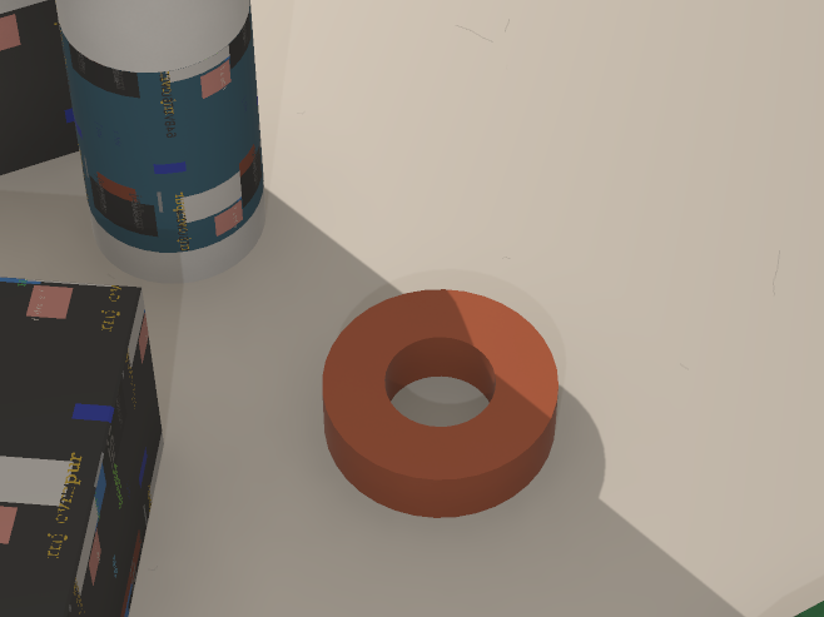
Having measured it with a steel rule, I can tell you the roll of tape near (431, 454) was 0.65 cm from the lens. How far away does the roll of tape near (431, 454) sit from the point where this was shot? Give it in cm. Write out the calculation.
0.65 cm can't be right, so I'll go by the picture.
Physical span ≈ 6.6 cm
Endpoints: (323, 403), (556, 403)
Span in pixels = 556 - 323 = 233 px
Focal length ≈ 2290 px
Depth = focal length * physical span / span in pixels = 2290 * 6.6 / 233 = 64.9 cm
